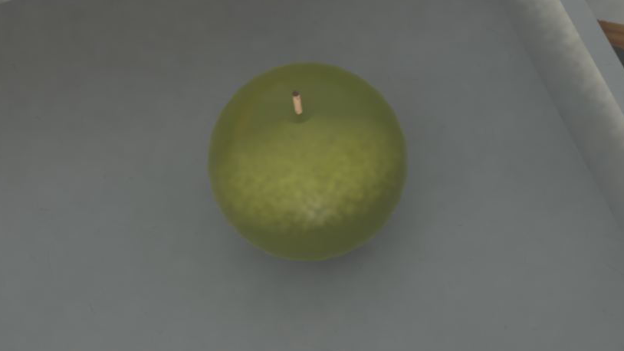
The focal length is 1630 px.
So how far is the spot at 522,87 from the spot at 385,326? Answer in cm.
11.2
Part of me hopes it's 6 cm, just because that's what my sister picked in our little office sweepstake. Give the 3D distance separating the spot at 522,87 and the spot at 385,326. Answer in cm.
11.2
